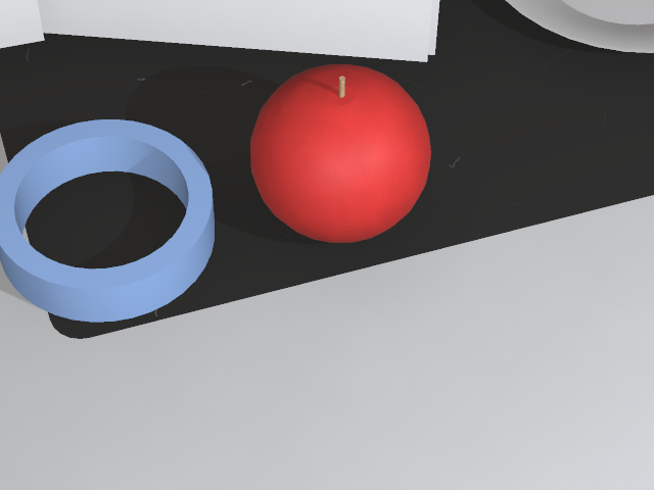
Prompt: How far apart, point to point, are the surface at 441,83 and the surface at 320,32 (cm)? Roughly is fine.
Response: 6 cm

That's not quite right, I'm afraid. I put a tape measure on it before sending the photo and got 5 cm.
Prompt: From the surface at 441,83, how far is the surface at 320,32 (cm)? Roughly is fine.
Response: 5 cm

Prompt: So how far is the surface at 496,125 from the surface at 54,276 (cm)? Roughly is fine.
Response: 18 cm

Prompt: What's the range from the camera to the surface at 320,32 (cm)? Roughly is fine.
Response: 60 cm

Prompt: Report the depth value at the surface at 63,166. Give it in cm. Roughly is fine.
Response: 56 cm

